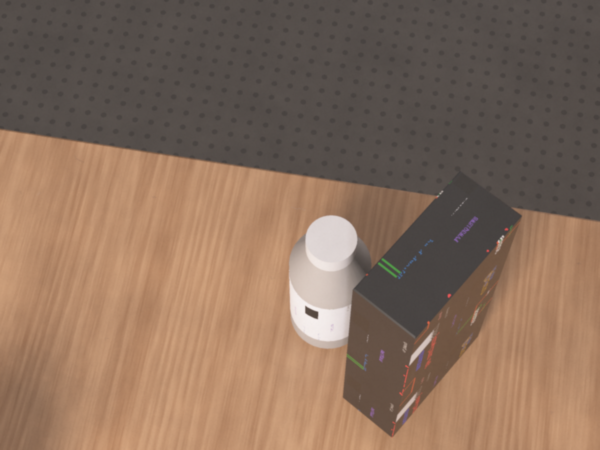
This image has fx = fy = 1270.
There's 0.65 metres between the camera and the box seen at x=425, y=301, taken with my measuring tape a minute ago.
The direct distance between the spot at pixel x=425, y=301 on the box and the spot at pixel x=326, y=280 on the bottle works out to 0.114 metres.
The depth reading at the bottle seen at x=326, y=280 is 0.753 metres.
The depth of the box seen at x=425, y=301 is 0.65 metres.
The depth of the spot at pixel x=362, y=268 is 0.762 metres.
